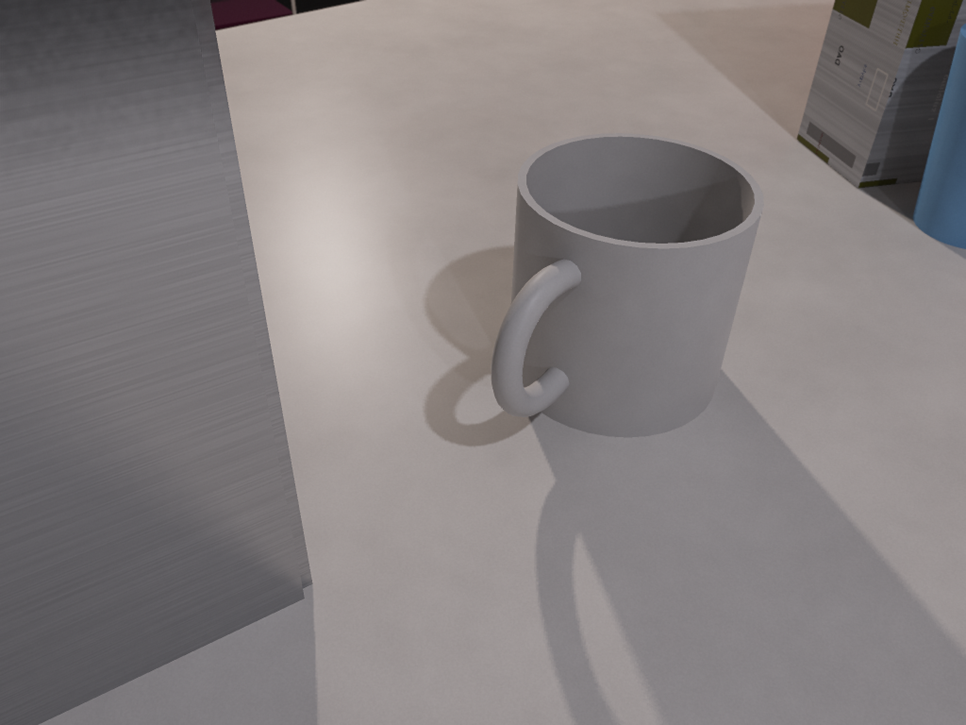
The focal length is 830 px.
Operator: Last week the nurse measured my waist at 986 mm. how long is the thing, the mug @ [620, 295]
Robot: About 114 mm.
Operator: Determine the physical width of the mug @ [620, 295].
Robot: About 78 mm.
